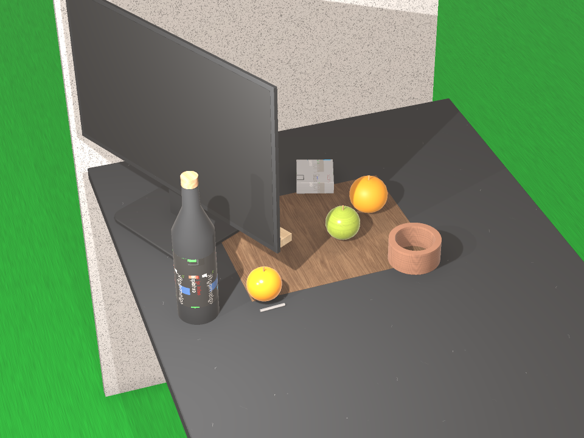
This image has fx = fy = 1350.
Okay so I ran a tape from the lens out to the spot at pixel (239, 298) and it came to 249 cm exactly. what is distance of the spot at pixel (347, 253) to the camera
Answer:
Roughly 259 cm.
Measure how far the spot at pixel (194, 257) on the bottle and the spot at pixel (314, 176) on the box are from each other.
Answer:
Roughly 49 cm.
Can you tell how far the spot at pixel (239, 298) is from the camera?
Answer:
249 cm.
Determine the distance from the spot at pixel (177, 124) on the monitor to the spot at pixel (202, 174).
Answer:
Roughly 10 cm.
